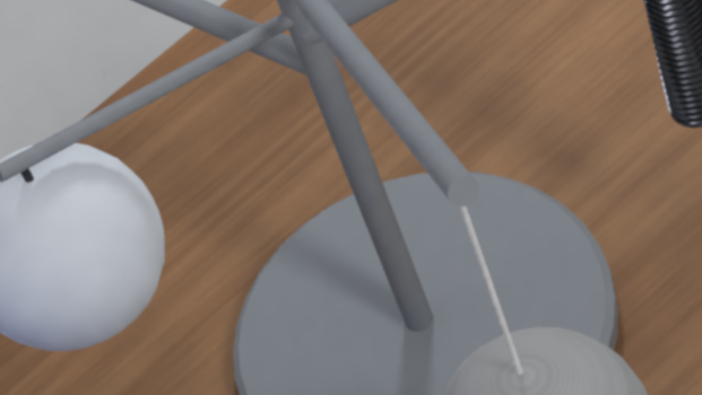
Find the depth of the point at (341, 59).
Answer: 0.758 m.
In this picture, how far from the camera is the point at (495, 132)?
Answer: 1.044 m.
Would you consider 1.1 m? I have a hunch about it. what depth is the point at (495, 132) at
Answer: 1.044 m.
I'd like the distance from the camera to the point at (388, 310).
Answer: 0.984 m.
